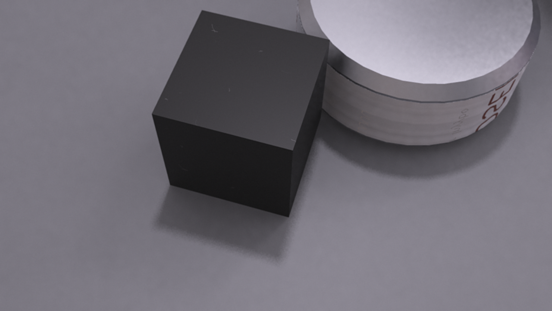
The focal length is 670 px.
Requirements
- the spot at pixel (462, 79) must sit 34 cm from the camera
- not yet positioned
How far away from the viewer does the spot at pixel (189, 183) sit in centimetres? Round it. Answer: 23 cm.
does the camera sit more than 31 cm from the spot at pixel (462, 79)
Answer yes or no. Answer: No.
